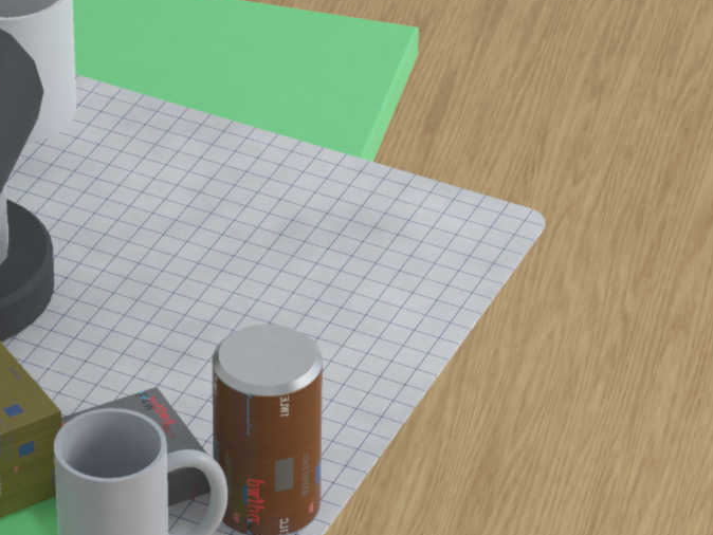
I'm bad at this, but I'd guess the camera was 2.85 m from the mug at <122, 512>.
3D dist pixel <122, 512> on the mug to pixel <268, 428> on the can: 0.11 m
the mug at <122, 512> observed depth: 2.12 m
